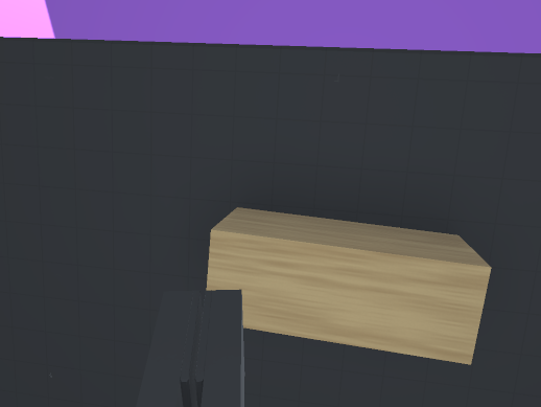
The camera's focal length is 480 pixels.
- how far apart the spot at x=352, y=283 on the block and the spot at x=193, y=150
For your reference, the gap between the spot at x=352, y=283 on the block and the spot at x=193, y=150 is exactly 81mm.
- 81mm
